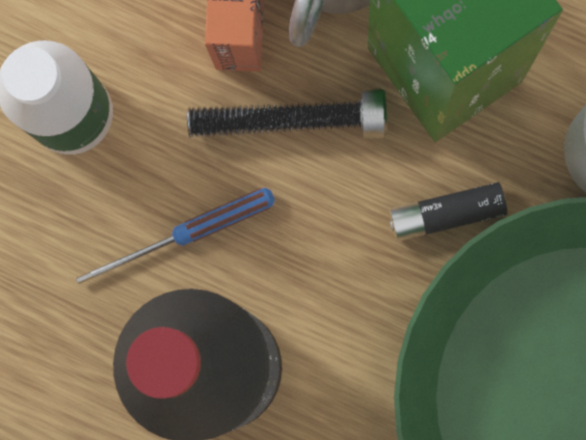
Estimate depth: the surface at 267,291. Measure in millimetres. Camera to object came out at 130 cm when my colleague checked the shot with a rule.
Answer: 1300 mm
